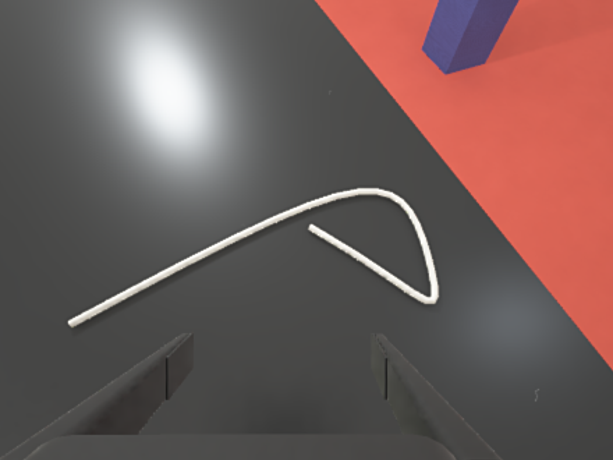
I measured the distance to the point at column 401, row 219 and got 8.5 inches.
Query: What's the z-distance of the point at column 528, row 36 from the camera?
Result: 58 inches
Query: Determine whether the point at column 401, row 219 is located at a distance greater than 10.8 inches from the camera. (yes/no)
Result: No
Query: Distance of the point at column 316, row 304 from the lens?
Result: 7.4 inches
